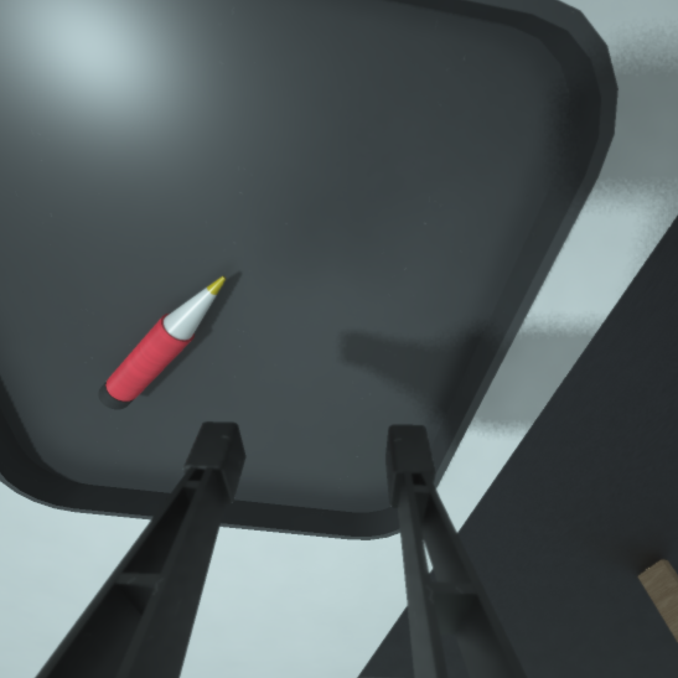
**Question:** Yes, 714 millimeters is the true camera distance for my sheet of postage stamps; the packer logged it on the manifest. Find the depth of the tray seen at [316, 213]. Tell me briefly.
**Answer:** The tray seen at [316, 213] is at a depth of 136 millimeters.

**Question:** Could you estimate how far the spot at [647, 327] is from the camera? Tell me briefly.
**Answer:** The depth of the spot at [647, 327] is 1267 millimeters.

